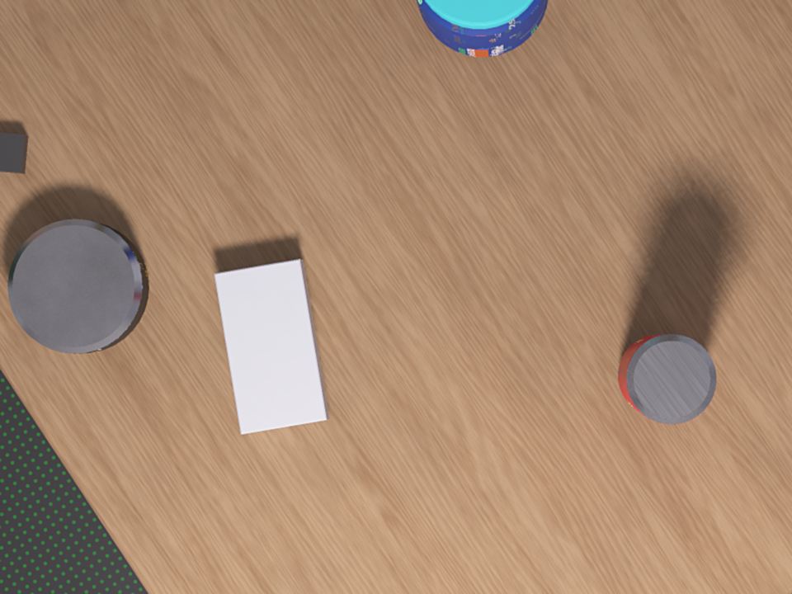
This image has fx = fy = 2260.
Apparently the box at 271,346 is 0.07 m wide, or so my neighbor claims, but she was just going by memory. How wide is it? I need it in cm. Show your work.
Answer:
Distance ≈ 143.6 cm
Endpoints: (228, 353), (315, 339)
Span in pixels = √((315 − 228)² + (353 − 339)²) = 88 px
Physical span = distance × span in pixels / focal length = 143.6 × 88 / 2260 = 5.6 cm
